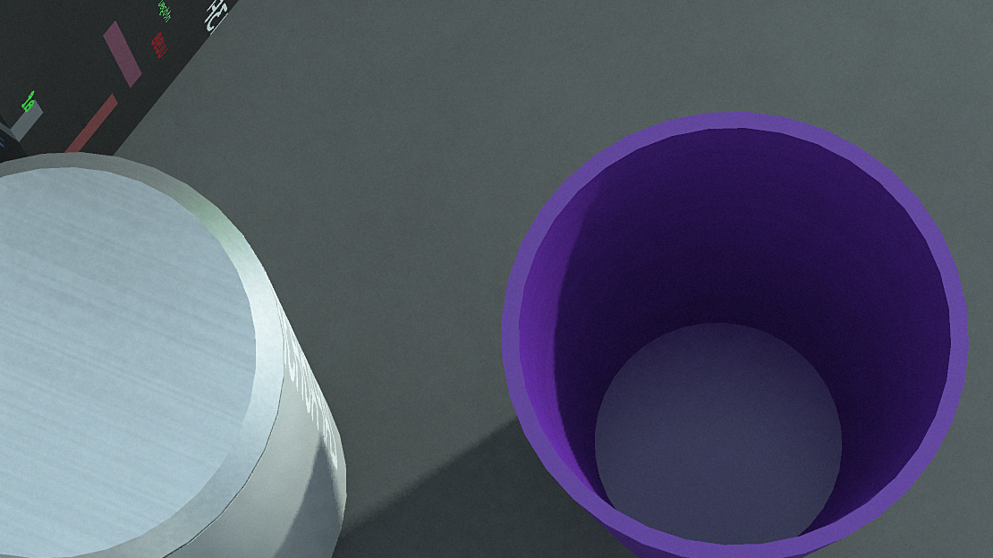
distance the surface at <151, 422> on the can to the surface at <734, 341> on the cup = 5.9 inches
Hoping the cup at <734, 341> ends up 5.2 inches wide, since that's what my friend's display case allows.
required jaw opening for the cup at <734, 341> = 3.1 inches
